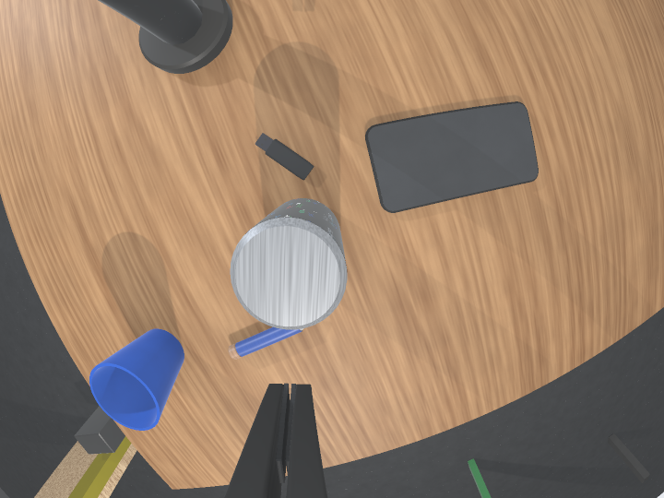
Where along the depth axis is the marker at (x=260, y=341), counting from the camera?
31.1 cm
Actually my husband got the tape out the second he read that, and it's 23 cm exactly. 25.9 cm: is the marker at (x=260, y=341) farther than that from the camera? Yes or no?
No
